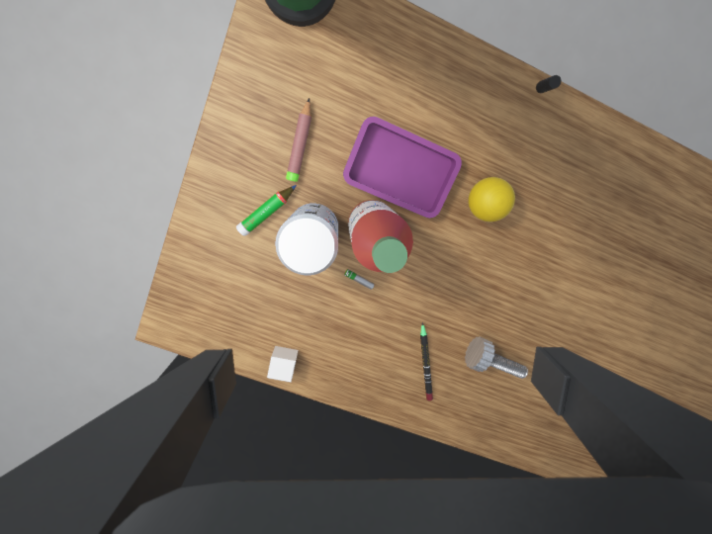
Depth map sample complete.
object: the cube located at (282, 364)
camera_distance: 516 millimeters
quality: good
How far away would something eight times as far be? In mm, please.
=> 4128 millimeters
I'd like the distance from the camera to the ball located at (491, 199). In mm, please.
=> 446 millimeters
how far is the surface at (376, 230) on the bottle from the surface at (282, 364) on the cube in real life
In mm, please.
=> 271 millimeters
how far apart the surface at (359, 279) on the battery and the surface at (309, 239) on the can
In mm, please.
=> 149 millimeters
